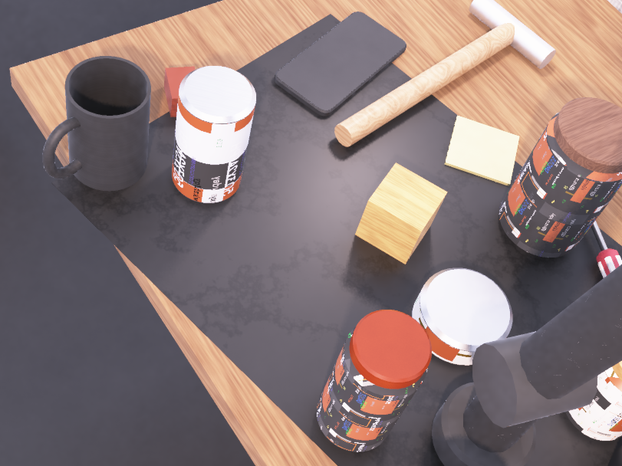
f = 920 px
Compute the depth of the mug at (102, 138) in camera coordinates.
About 0.79 meters

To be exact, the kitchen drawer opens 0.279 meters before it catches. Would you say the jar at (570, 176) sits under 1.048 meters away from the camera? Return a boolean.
True

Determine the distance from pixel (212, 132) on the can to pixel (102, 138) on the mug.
About 0.097 meters

